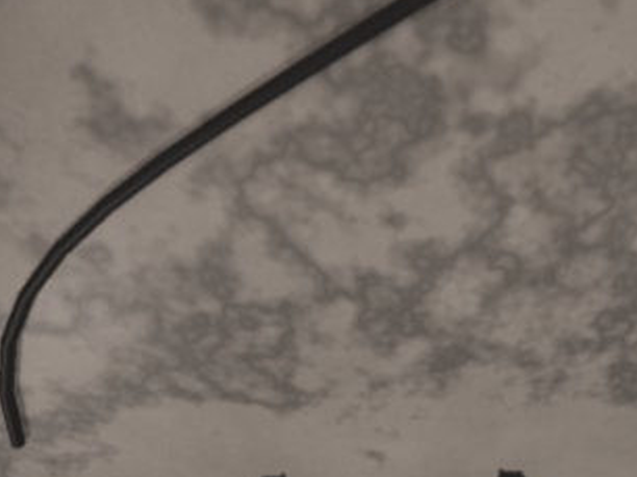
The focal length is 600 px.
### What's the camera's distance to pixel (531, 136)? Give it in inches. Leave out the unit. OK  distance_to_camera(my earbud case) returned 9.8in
6

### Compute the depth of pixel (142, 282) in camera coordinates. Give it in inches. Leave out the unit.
7.6

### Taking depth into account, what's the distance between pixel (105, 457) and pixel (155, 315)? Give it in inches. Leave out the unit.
3.2

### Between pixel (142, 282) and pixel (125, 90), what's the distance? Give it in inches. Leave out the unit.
2.4

